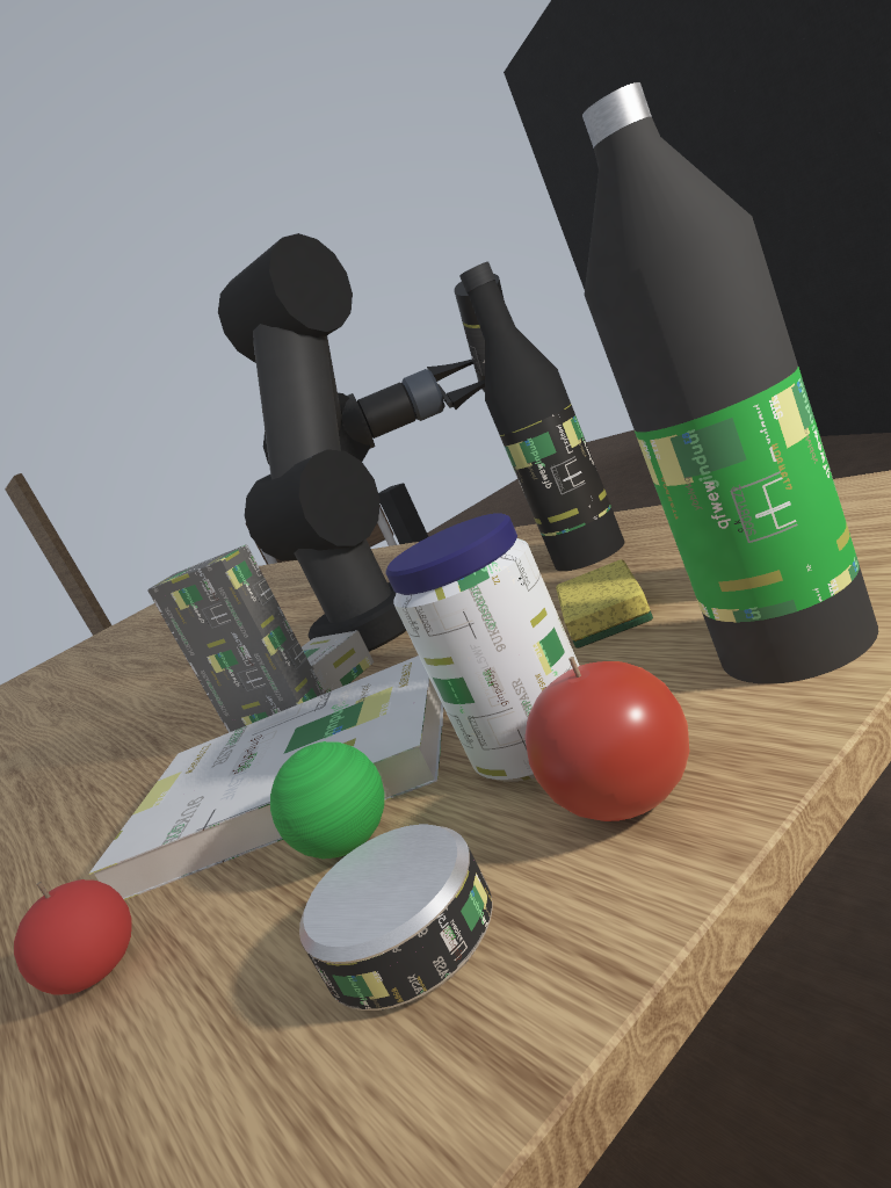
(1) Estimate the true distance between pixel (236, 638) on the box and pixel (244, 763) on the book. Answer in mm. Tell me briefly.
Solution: Roughly 119 millimetres in a straight line.
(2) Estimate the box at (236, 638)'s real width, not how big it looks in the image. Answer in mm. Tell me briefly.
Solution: About 96 millimetres.
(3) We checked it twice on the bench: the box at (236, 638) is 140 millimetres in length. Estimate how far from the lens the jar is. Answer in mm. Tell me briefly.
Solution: 403 millimetres from the camera.
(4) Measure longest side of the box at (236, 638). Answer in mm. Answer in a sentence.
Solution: It's 140 millimetres long.
